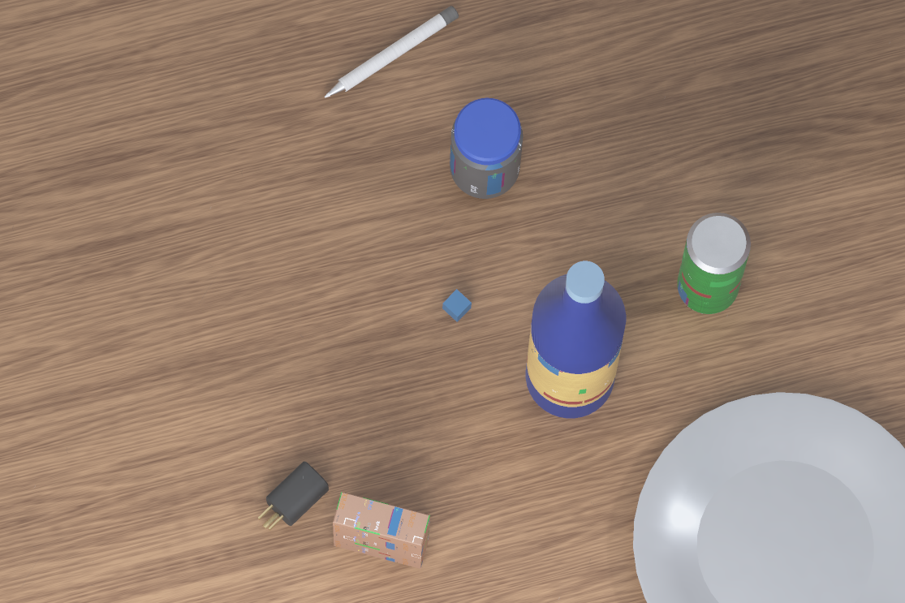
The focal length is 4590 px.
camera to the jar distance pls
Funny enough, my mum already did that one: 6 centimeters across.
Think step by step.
Real size ≈ 6.0 cm, as given
Opposite edges: (450, 146), (521, 150)
Size in the image = √((521 - 450)² + (150 - 146)²) = 71 px
Distance = focal length · real size / size in the image = 4590 · 6.0 / 71 = 387.9 cm
